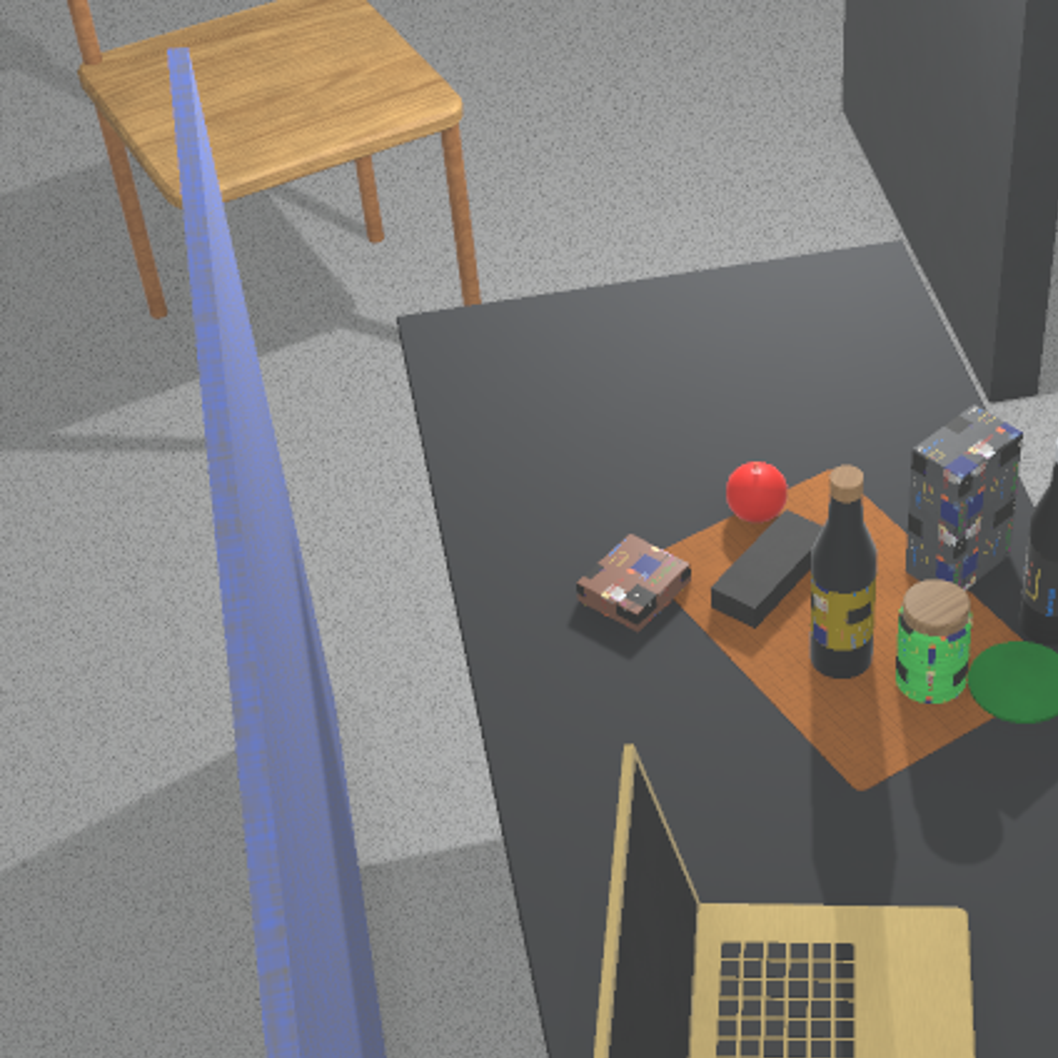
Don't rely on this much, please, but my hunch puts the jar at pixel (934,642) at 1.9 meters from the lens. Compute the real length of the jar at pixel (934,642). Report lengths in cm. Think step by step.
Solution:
Distance from the camera ≈ 194.8 cm
Endpoints: (929, 702), (938, 581)
Apparent span = sqrt((938 - 929)^2 + (702 - 581)^2) = 121 px
Focal length ≈ 2110 px
Actual span = distance from the camera * apparent span / focal length = 194.8 * 121 / 2110 = 11.2 cm
